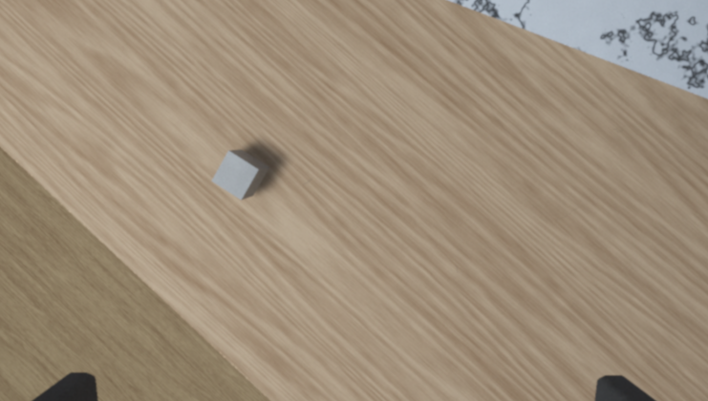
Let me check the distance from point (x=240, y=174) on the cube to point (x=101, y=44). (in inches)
5.3 in.
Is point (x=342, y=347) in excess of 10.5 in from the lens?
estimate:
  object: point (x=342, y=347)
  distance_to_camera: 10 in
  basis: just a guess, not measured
Yes.
